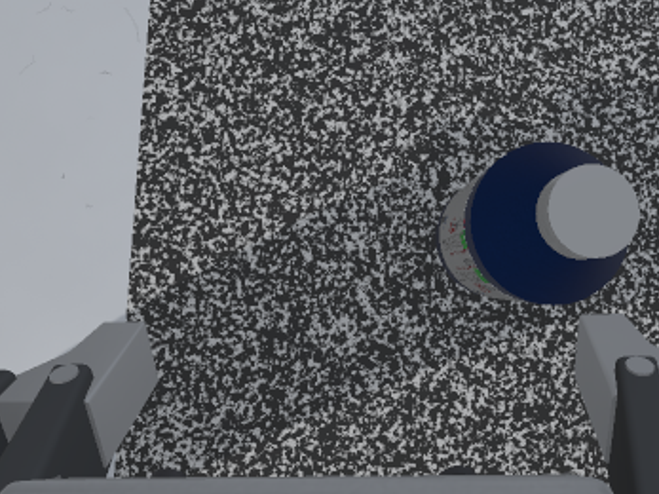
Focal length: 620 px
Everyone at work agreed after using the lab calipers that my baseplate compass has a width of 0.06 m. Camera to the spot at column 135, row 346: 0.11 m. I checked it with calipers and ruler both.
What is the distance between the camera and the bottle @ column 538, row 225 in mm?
170 millimeters

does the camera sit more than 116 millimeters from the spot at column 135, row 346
No

